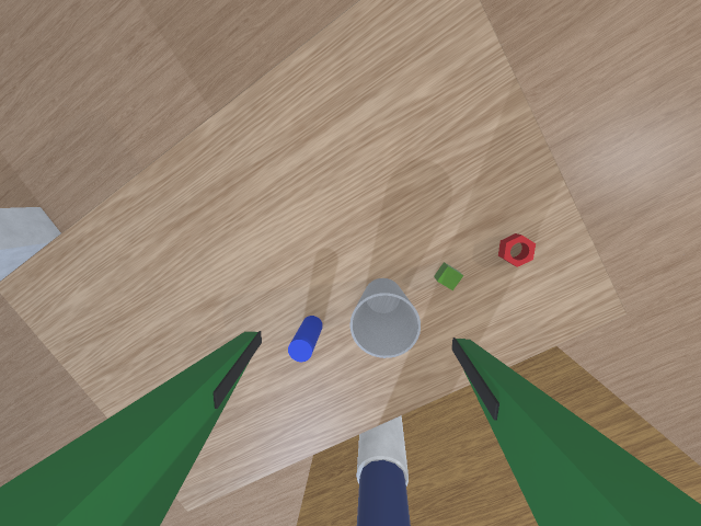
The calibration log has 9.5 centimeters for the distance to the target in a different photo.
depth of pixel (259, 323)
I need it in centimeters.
It's roughly 47.5 centimeters from the lens.

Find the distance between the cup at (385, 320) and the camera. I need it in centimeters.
Around 42.8 centimeters.

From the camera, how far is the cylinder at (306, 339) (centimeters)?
Depth: 39.2 centimeters.

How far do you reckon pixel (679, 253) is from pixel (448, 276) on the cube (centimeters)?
Estimated: 115.1 centimeters.

